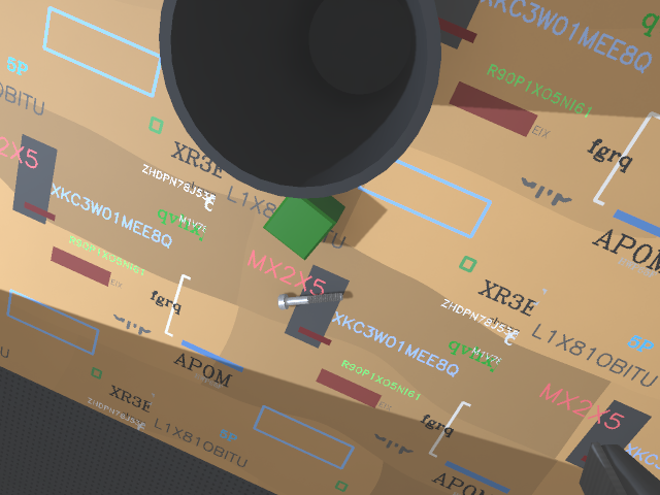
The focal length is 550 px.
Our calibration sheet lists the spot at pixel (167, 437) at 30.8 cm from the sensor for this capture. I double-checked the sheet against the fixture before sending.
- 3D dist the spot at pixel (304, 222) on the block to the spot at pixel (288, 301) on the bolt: 5 cm
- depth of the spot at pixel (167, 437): 30.8 cm
